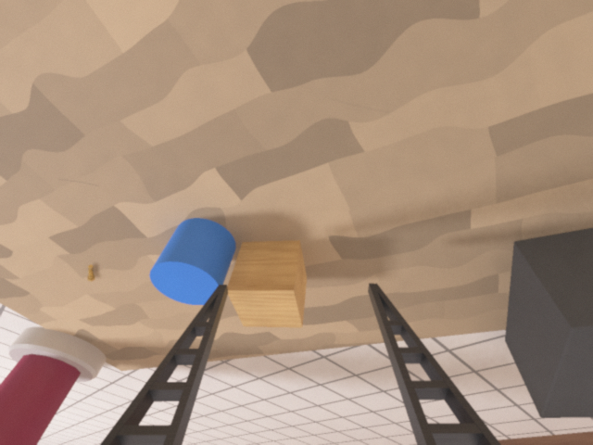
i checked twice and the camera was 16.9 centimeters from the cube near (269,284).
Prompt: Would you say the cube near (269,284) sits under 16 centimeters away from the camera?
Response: nope

